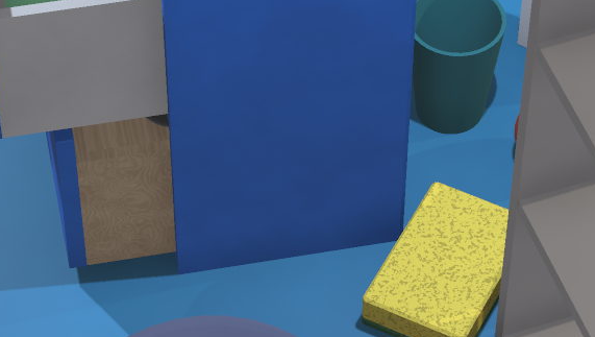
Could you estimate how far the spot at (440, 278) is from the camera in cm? 162
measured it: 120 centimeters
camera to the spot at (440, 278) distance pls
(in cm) 120
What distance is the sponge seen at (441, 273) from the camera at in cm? 120
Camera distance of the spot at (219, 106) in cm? 114
